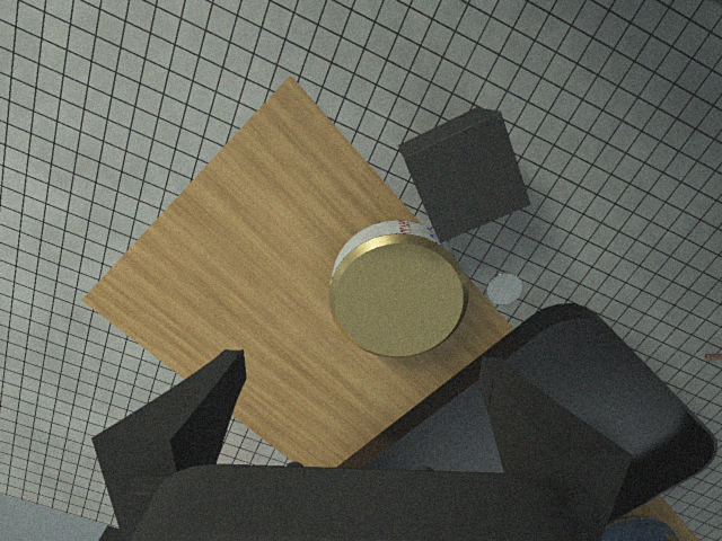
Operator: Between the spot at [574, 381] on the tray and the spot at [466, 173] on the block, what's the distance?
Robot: Looks like 7.8 inches.
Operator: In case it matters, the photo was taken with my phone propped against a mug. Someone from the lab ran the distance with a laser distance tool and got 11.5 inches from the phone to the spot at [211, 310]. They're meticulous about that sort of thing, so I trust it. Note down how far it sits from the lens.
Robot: It's 11.5 inches away.
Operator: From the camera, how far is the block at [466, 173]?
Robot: It's 7.9 inches away.
